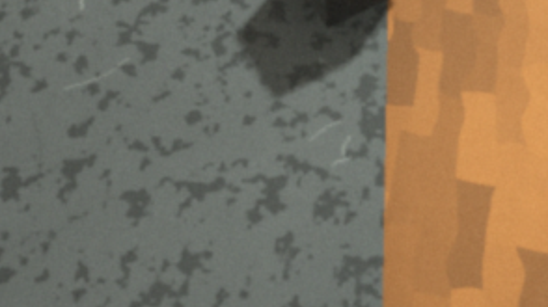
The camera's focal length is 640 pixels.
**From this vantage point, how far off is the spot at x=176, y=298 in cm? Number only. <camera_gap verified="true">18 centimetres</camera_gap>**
18

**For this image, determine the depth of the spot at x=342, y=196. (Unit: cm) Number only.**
18.6

